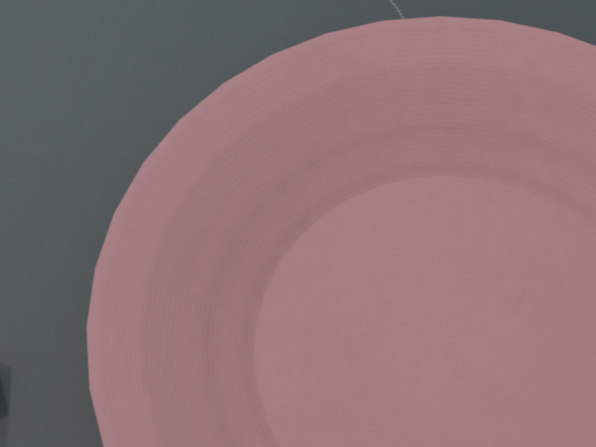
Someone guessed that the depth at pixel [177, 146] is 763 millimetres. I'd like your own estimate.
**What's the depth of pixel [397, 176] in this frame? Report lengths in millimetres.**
About 363 millimetres

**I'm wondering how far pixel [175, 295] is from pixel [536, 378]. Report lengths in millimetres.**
About 83 millimetres

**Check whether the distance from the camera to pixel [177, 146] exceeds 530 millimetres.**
No

